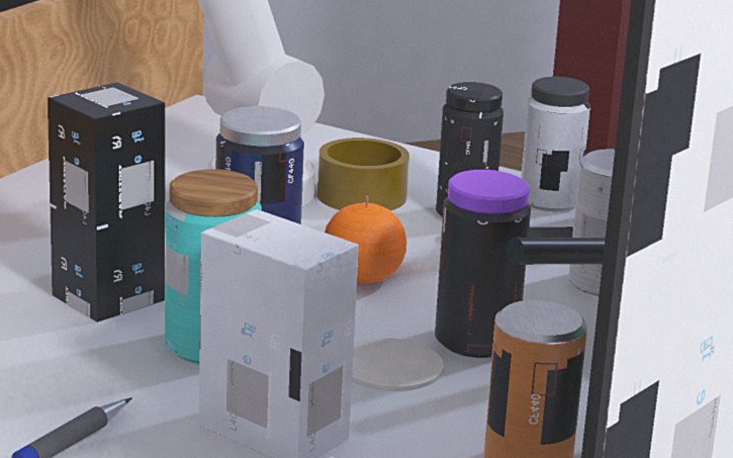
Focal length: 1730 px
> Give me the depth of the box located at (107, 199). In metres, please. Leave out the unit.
1.445
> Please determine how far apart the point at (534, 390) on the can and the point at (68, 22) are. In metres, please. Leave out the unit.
0.803
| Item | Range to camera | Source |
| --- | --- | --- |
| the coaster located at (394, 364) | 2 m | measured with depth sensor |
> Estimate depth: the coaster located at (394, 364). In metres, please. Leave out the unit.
2
